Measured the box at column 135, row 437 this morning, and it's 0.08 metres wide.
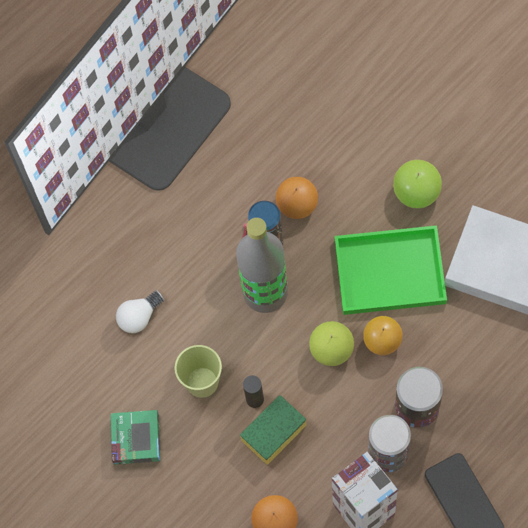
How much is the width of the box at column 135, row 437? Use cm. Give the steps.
Real size = 8.0 cm (given)
So the width is 8.0 cm.
